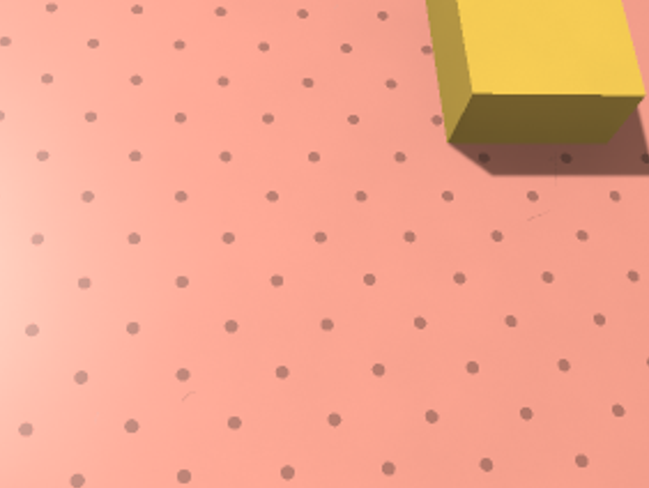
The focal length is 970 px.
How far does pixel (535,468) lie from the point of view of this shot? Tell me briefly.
0.24 meters, roughly.
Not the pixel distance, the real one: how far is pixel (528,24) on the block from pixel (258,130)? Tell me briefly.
Just about 0.079 meters.
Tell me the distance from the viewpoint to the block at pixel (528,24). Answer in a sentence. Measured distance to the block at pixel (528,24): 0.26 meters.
I'll go with the given 0.26 meters.
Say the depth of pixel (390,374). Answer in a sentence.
The camera is 0.241 meters from pixel (390,374).
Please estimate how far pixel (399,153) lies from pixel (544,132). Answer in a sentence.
It comes to 0.041 meters.
